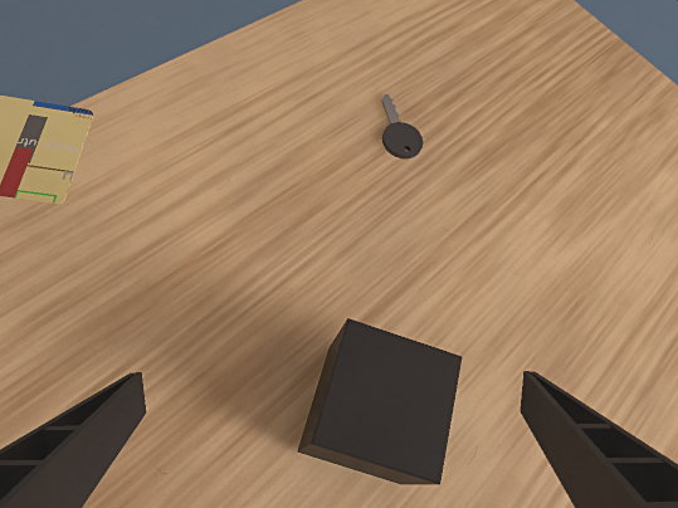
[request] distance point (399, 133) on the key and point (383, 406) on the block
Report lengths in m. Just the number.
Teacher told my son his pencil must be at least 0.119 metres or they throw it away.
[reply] 0.161
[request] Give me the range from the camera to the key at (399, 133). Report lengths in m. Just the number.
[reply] 0.271
